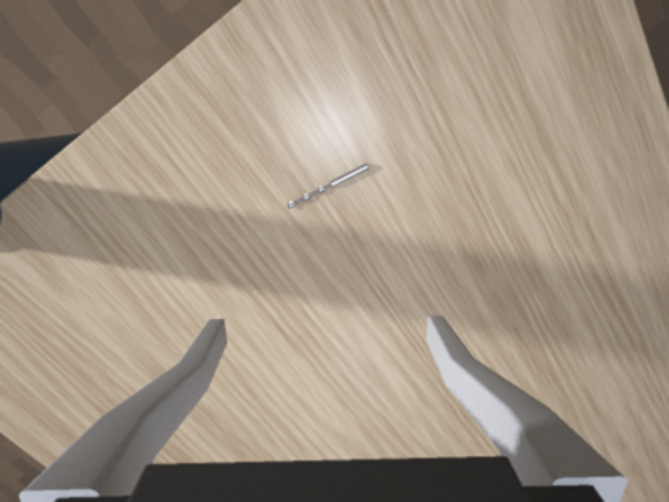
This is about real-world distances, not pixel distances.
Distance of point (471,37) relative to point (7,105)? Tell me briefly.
About 1165 mm.
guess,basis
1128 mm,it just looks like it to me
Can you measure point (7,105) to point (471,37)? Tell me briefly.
roughly 1165 mm
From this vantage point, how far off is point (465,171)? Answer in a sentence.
Its depth is about 334 mm.
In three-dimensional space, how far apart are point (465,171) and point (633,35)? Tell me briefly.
Straight line: 158 mm.
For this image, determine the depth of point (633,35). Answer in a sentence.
The camera is 295 mm from point (633,35).
